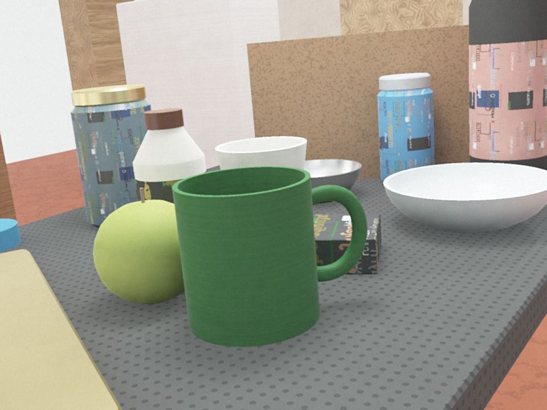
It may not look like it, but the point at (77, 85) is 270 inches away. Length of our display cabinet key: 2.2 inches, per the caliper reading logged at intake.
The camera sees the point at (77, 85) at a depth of 270 inches.
